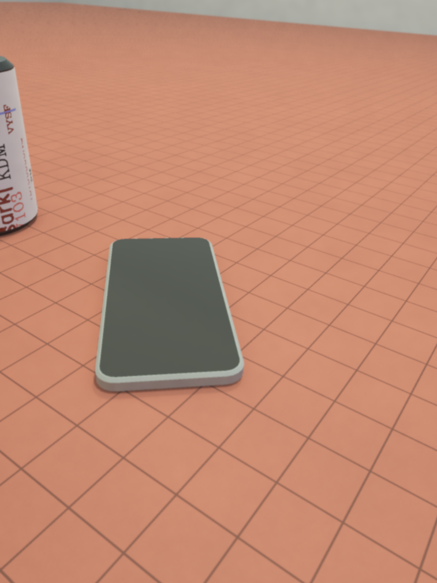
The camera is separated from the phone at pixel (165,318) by 25.2 cm.
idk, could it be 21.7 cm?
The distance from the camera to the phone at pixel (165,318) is 25.2 cm.
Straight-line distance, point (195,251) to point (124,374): 12.4 cm.
